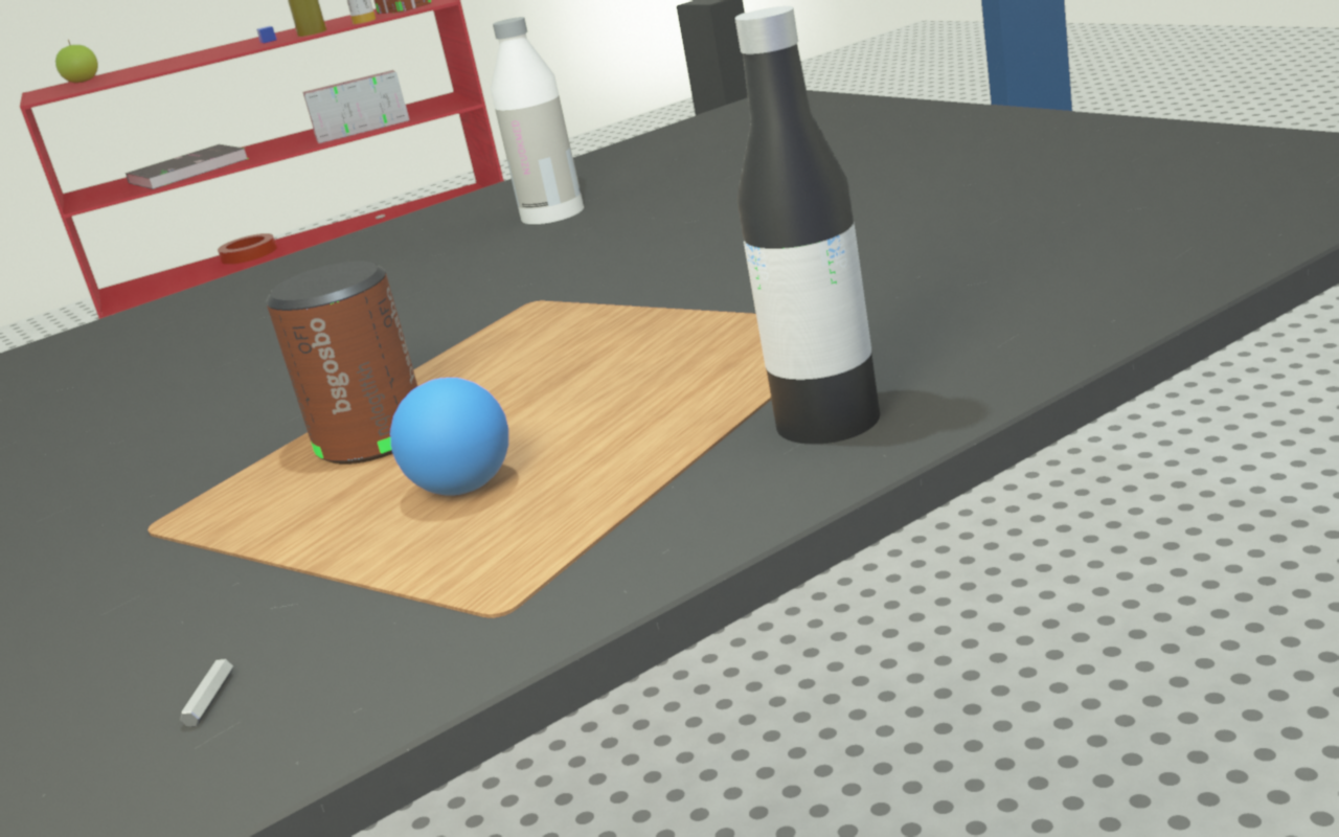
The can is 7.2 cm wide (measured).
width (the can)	7.2 cm
